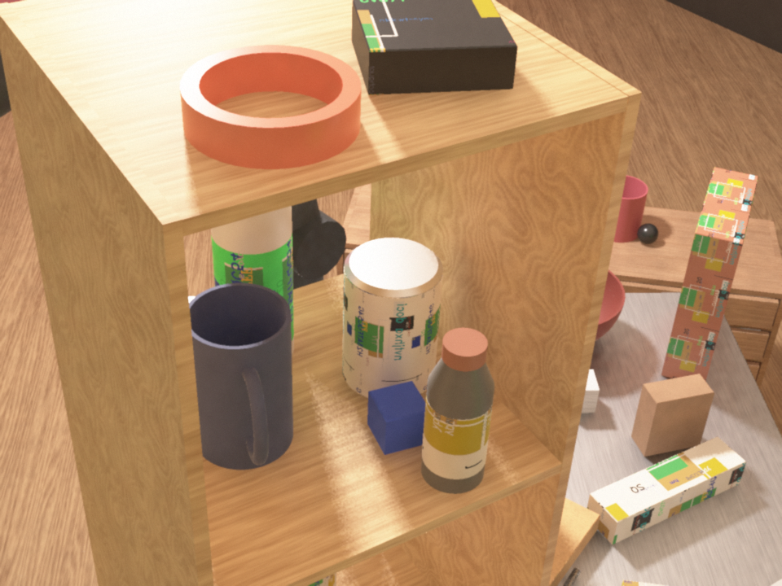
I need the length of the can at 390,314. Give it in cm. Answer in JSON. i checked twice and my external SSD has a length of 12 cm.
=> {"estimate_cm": 11.2}
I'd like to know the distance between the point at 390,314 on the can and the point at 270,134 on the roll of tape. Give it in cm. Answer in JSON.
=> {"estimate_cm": 28.5}
